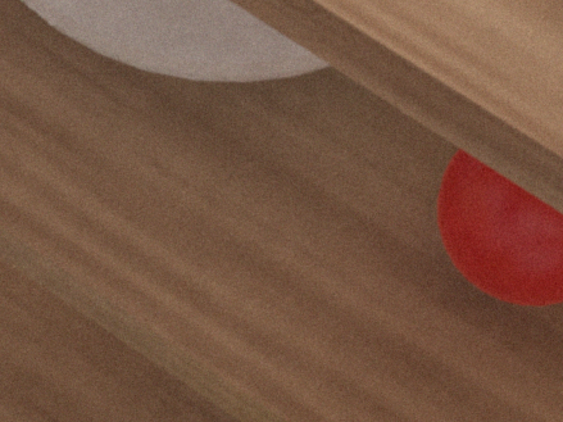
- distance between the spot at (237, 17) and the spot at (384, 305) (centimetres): 7.4
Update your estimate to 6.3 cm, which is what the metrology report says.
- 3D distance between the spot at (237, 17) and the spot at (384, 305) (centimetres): 6.3
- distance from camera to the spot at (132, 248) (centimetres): 55.5
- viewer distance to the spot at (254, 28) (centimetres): 57.2
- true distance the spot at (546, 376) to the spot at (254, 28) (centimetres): 8.6
